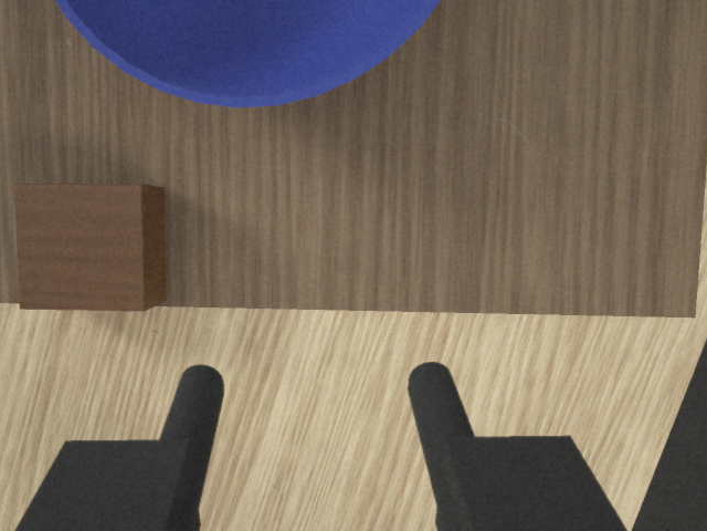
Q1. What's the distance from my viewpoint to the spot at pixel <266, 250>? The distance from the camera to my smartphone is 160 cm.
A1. about 22.1 cm

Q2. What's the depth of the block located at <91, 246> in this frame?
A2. about 19.4 cm

